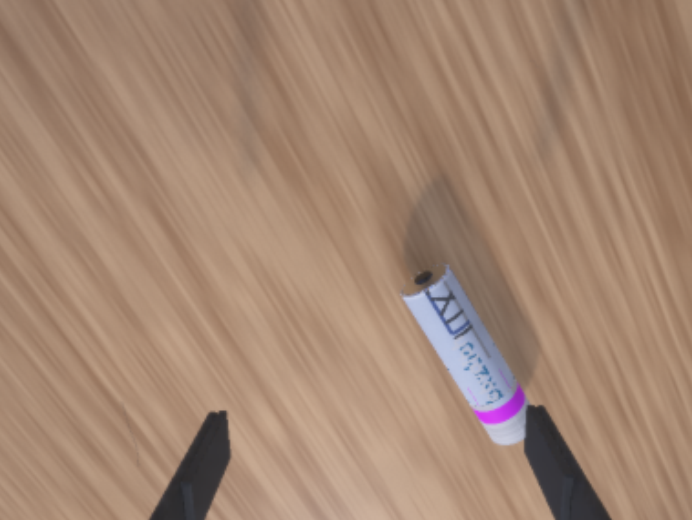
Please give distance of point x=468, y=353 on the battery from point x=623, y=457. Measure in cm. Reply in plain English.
They're about 8.9 cm apart.
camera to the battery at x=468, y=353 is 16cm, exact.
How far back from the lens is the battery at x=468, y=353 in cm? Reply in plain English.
The stated value is 16 cm.
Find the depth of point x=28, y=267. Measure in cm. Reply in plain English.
17.3 cm from the camera.
